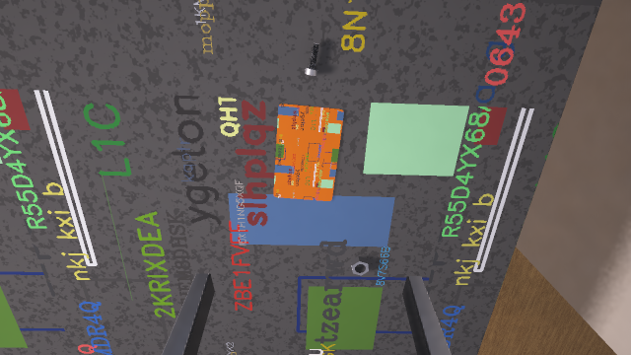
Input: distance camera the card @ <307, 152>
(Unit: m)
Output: 0.291
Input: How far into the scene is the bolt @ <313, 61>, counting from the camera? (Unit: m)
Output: 0.254
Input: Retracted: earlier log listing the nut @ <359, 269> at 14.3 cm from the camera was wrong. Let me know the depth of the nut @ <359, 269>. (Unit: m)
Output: 0.342
